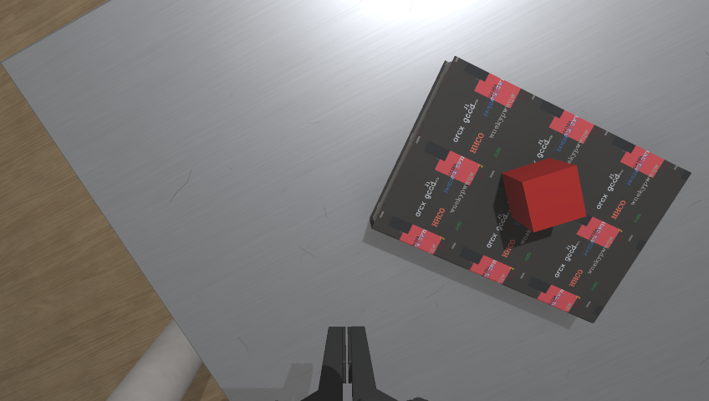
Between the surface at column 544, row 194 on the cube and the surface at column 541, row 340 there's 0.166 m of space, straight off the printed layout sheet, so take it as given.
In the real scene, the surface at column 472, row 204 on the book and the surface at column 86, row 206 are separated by 1.092 m, point to point.
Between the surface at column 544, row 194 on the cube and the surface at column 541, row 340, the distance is 0.166 m.
